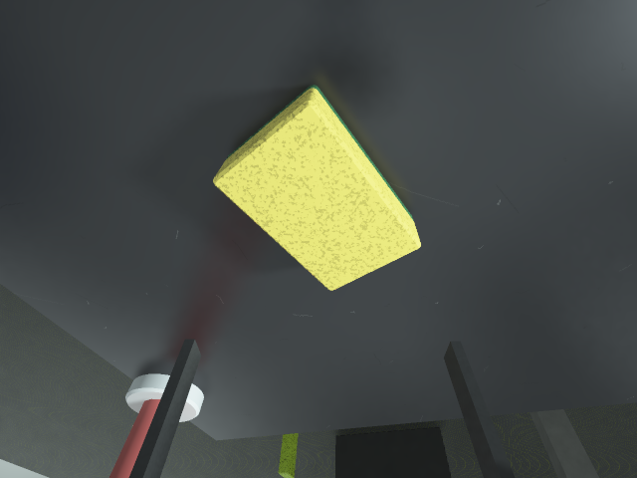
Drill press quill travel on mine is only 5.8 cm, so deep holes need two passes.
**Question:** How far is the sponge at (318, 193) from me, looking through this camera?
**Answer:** 17.8 cm.

